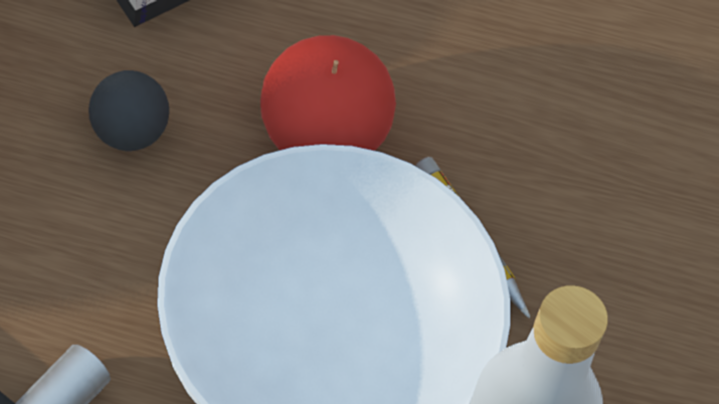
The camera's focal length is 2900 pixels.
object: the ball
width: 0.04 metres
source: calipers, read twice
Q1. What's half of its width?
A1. 0.02 metres

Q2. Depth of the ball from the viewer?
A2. 1.44 metres

